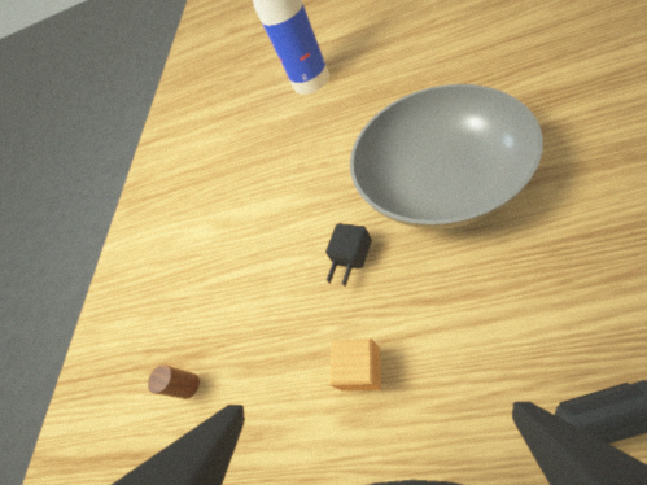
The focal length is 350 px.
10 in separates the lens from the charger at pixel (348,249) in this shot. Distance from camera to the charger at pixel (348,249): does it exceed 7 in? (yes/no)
yes
